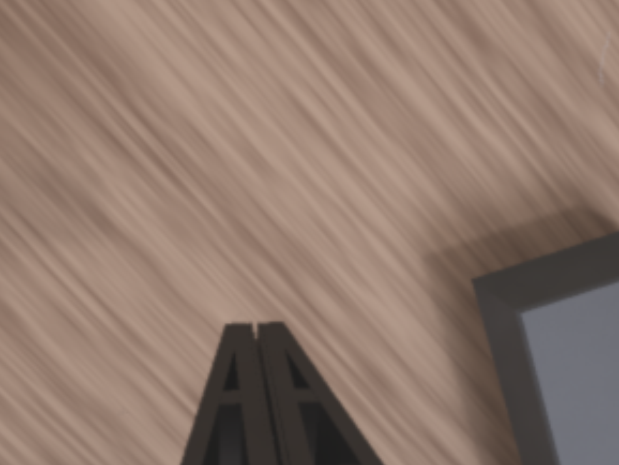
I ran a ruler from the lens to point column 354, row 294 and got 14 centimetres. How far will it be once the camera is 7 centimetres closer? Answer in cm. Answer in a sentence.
That comes to 7 centimetres.
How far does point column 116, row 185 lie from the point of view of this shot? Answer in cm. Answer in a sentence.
The camera sees point column 116, row 185 at a depth of 13 centimetres.
